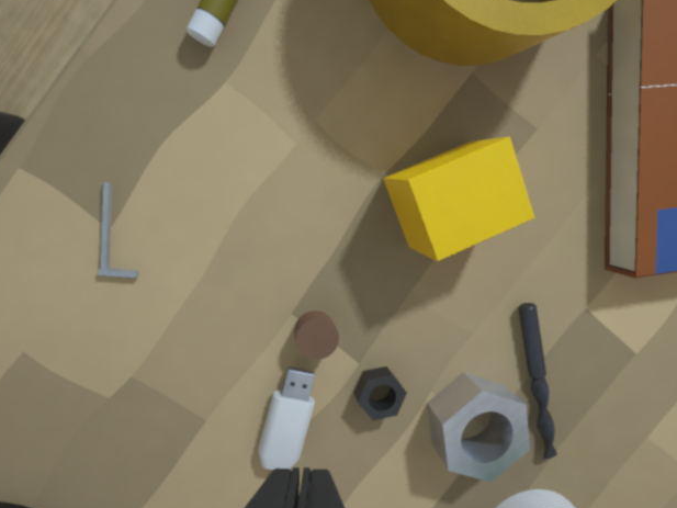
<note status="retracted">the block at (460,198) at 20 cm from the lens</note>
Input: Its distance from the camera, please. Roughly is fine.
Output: Roughly 18 cm from the viewpoint.
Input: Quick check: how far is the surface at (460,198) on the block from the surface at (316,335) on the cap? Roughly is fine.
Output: Roughly 8 cm in a straight line.
